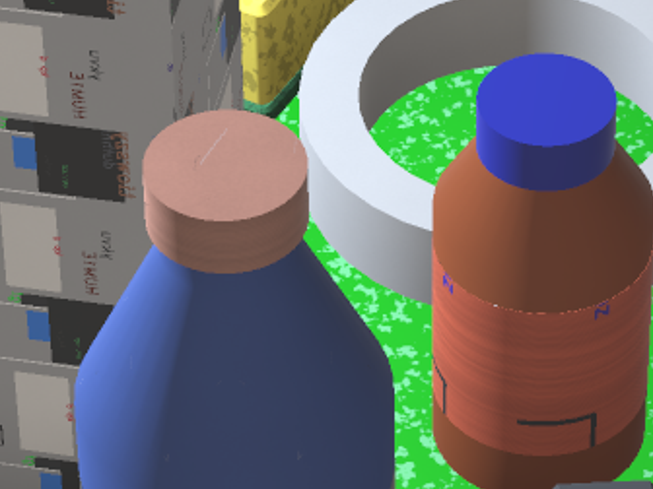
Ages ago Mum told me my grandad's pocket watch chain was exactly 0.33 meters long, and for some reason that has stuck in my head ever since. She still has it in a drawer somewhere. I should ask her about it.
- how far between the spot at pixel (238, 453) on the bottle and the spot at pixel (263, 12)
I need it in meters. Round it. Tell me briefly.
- Roughly 0.27 meters in a straight line.
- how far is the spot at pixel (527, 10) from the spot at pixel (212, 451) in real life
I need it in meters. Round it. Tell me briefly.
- roughly 0.31 meters
